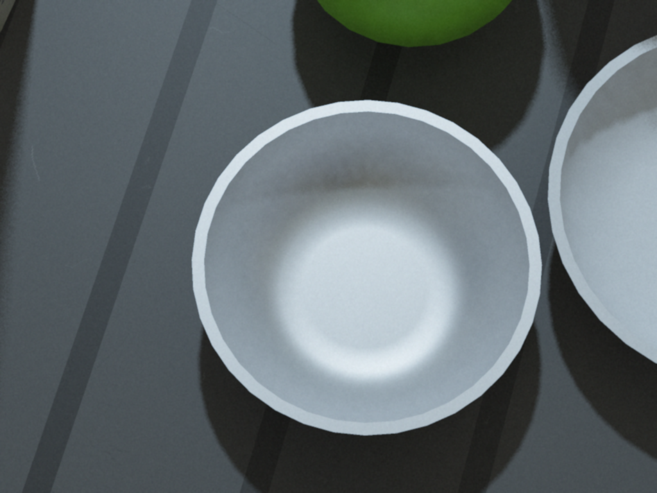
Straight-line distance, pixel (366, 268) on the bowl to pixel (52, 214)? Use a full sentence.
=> The straight-line distance between pixel (366, 268) on the bowl and pixel (52, 214) is 3.4 in.
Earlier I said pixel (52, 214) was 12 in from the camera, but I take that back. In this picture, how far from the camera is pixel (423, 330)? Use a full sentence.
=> Seen from the camera, pixel (423, 330) lies at a depth of 17.2 in.
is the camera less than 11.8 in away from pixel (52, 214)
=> no
